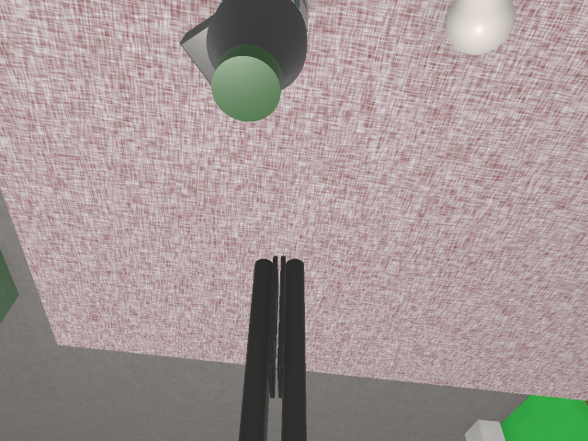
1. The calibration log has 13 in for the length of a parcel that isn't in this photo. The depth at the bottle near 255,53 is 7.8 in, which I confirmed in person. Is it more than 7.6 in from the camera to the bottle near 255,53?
yes
